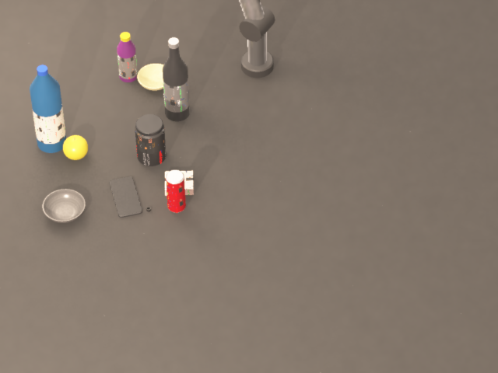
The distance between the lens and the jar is 5.24 meters.
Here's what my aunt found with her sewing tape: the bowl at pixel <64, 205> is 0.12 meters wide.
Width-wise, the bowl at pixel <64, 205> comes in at 0.12 meters.
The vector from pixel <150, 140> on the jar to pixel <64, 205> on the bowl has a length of 0.31 meters.
